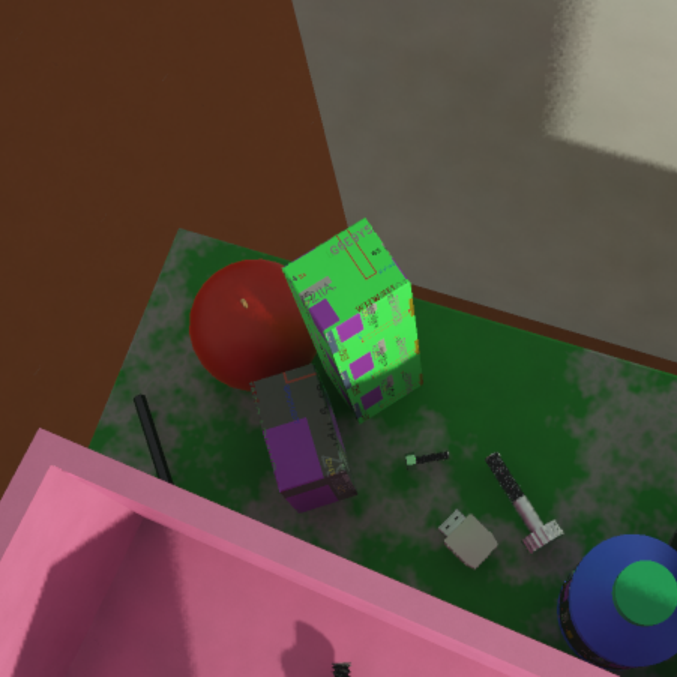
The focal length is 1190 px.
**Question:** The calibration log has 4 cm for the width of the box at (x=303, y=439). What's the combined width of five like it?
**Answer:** 20 cm

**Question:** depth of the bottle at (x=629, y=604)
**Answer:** ~57 cm

